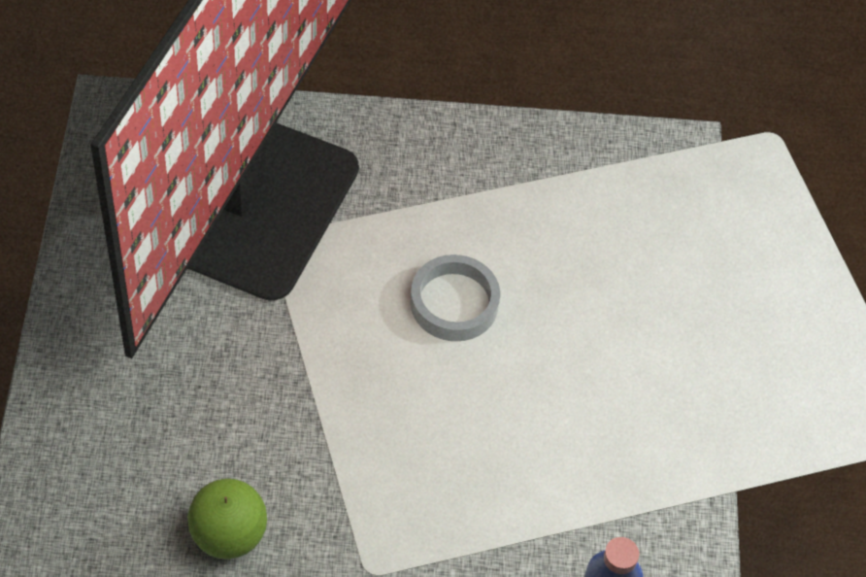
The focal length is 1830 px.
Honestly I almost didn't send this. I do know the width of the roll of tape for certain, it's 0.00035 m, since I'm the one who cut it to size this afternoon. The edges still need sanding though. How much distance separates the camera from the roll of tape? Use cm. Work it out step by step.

0.00035 m can't be right, so I'll go by the picture.
True size ~ 9.5 cm
Opposite edges: (411, 298), (499, 298)
Size in the image = 499 - 411 = 88 px
Depth = focal length * true size / size in the image = 1830 * 9.5 / 88 = 197.6 cm
